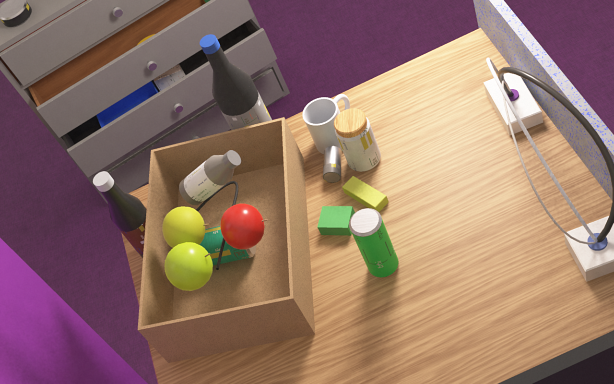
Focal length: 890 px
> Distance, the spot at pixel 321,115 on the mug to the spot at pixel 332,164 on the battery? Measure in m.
roughly 0.11 m
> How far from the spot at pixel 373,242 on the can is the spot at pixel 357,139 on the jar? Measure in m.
roughly 0.23 m
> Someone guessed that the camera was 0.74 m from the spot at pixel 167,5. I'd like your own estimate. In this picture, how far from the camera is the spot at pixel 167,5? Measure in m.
roughly 2.61 m
